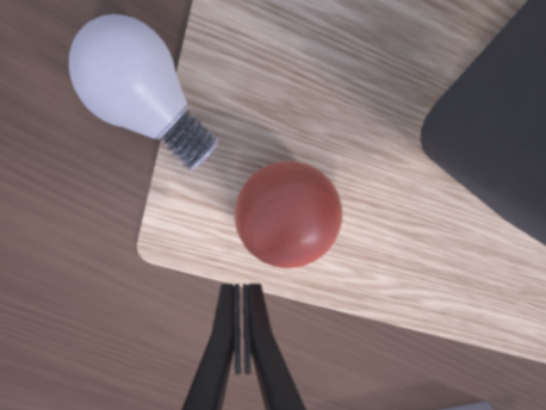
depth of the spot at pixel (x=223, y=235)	15.9 centimeters.
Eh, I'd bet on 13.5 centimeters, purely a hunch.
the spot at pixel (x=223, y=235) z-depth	15.9 centimeters.
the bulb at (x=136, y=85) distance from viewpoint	9.8 centimeters.
